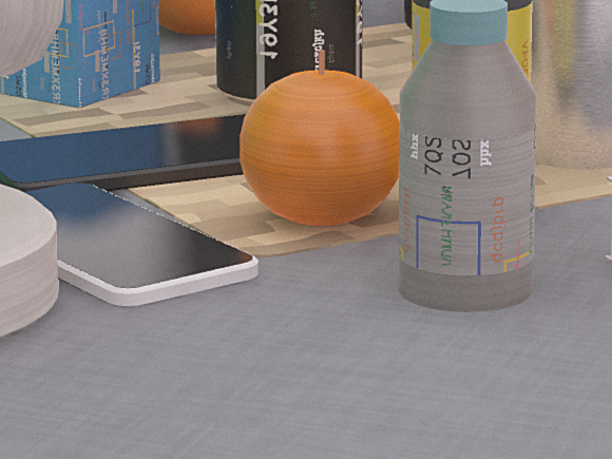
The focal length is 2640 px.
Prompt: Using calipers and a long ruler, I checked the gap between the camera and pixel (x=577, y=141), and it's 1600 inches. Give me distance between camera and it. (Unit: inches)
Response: Roughly 47.2 inches. The 1600 inches figure must have the wrong number or unit.

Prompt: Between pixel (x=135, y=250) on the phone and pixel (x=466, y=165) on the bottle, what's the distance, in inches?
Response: My estimate is 5.9 inches.

